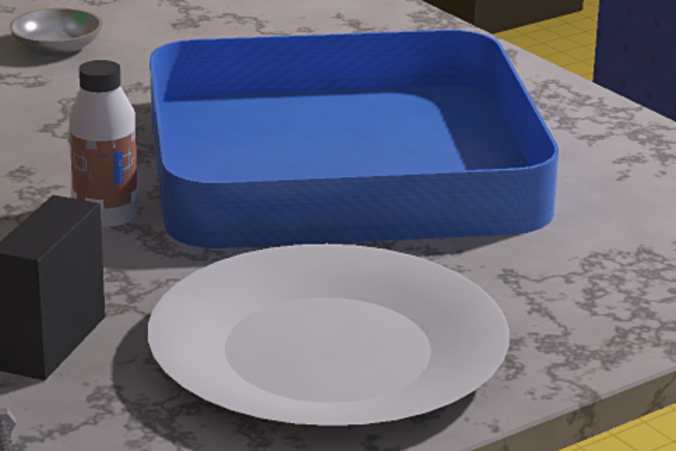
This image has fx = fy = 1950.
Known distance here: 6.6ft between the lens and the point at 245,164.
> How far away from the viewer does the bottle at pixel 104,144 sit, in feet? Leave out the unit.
6.1
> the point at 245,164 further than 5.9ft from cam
yes
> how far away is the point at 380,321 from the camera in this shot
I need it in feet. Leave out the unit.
5.6
